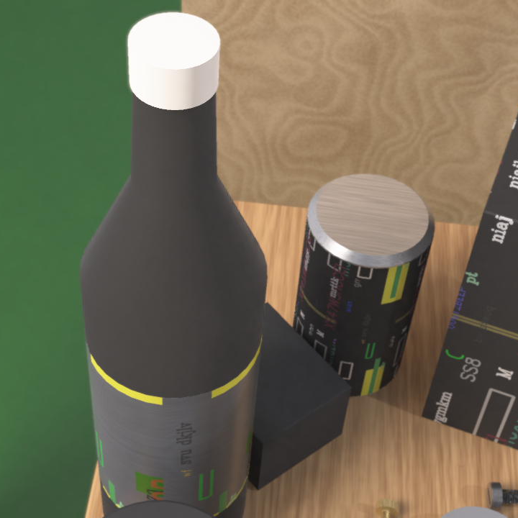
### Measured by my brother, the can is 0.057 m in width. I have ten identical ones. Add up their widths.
0.57 m

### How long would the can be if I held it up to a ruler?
0.1 m

